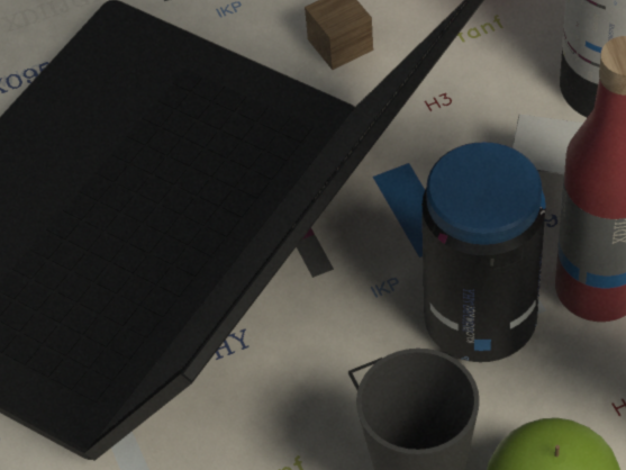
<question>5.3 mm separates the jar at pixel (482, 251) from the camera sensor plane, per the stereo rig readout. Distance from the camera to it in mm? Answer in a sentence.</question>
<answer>That 5.3 mm doesn't fit this picture. I'd estimate 1085 mm.</answer>
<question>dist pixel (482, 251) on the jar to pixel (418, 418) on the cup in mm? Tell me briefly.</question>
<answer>116 mm</answer>
